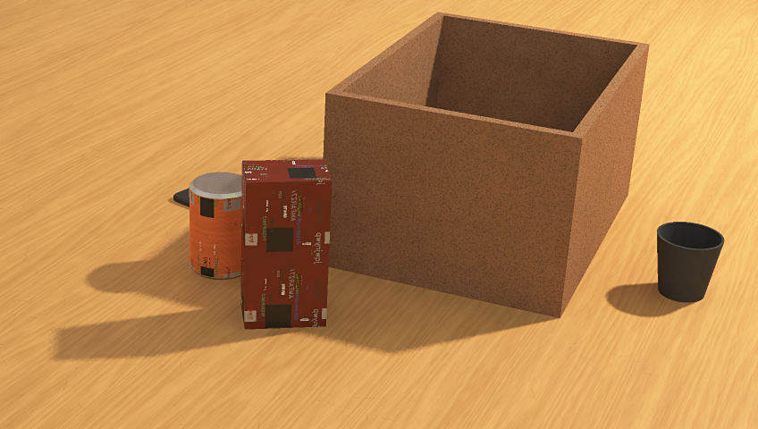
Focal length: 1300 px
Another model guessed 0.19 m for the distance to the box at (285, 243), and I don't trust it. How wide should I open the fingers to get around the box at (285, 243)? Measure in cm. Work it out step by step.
Depth ≈ 139.1 cm
Opposite edges: (242, 244), (329, 244)
Apparent size = 329 − 242 = 87 px
True size = depth × apparent size ÷ focal length = 139.1 × 87 ÷ 1300 = 9.3 cm
